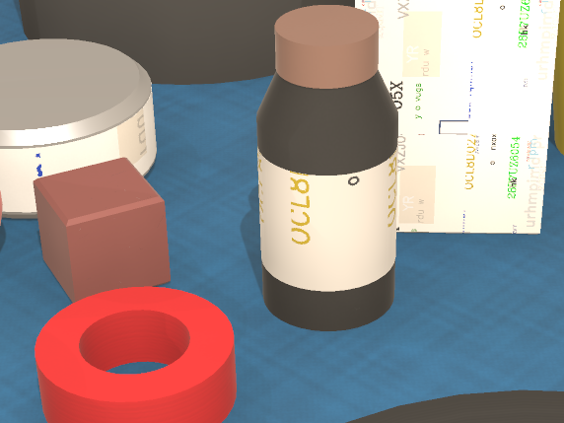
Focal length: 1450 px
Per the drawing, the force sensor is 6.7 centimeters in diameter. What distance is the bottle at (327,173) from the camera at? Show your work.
Real span ≈ 4.1 cm
Edge pixels: (258, 168), (396, 168)
Apparent span = 396 − 258 = 138 px
Depth = focal length × real span / apparent span = 1450 × 4.1 / 138 = 43.1 cm
